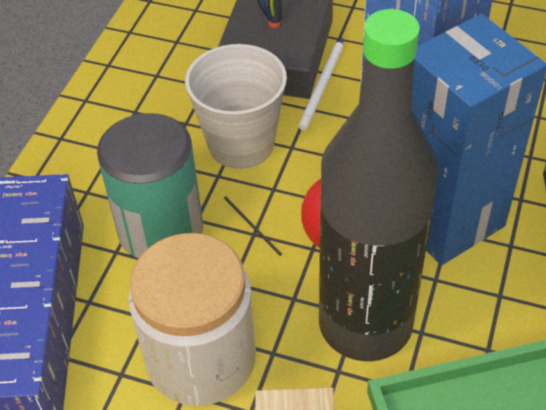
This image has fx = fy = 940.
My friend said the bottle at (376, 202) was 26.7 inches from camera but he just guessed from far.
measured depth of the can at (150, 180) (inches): 27.8
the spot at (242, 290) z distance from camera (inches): 25.2
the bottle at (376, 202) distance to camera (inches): 22.8
